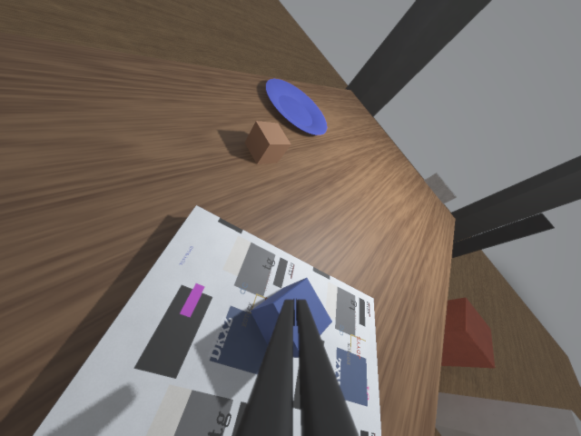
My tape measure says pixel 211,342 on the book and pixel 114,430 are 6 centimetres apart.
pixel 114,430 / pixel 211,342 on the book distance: 6 centimetres
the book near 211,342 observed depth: 15.4 centimetres
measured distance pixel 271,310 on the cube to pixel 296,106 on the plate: 44.2 centimetres
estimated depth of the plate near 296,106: 45.8 centimetres
